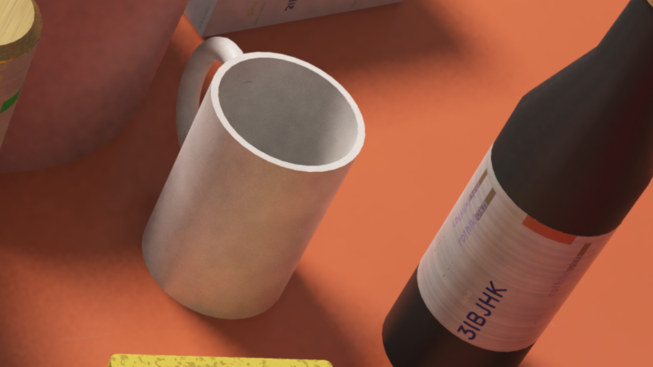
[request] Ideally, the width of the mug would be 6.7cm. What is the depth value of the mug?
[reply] ~72.9cm.
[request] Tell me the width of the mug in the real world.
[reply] ~6.6cm.
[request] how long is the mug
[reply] ~11.5cm.
